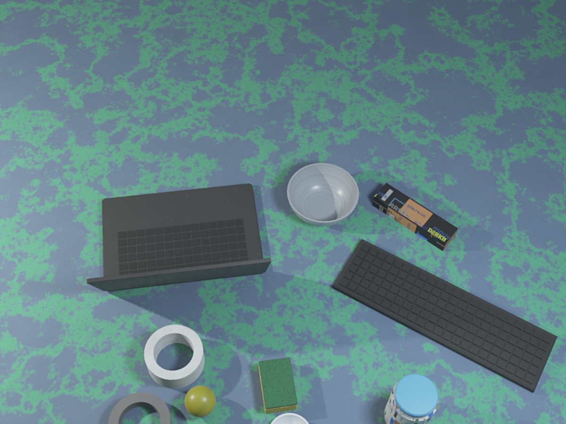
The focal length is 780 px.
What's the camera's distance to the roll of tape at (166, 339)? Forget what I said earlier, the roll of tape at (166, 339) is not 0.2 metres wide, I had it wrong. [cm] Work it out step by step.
Physical size: about 10.7 cm
Opposite edges: (146, 365), (202, 347)
Size in the image = sqrt((202 - 146)^2 + (365 - 347)^2) = 59 px
Distance from the camera = focal length * physical size / size in the image = 780 * 10.7 / 59 = 141.5 cm
